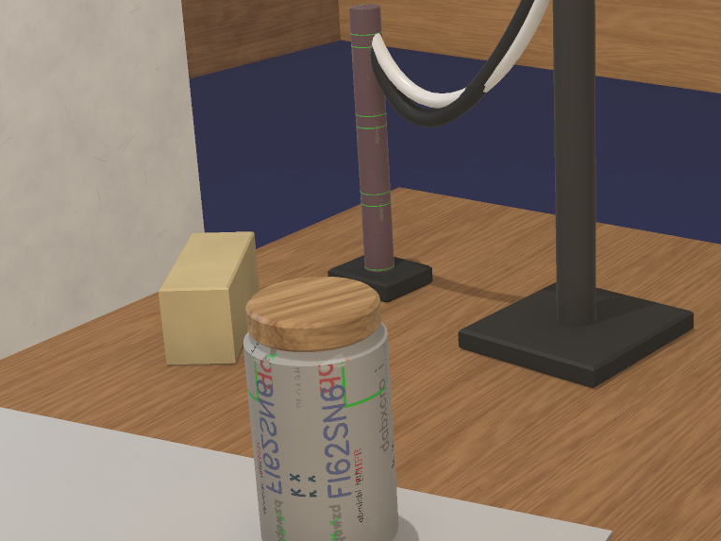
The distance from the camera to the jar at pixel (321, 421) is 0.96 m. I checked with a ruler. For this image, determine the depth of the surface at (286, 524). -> approximately 0.996 m
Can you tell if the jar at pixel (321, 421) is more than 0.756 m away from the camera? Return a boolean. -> true
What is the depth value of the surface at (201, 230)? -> approximately 2.13 m
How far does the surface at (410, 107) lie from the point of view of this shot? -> approximately 1.417 m
